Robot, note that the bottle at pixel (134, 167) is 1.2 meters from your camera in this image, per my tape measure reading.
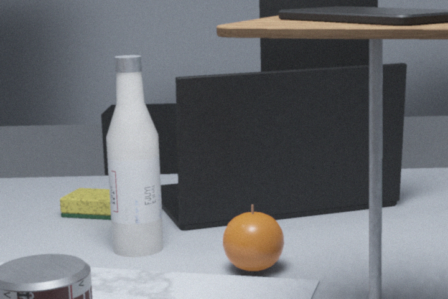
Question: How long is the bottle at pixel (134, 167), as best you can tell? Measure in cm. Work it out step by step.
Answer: Distance from the camera ≈ 120.0 cm (as stated)
Endpoints: (128, 56), (138, 256)
Size in pixels = √((138 − 128)² + (256 − 56)²) = 200 px
Focal length ≈ 870 px
Actual size = distance from the camera × size in pixels / focal length = 120.0 × 200 / 870 = 27.6 cm
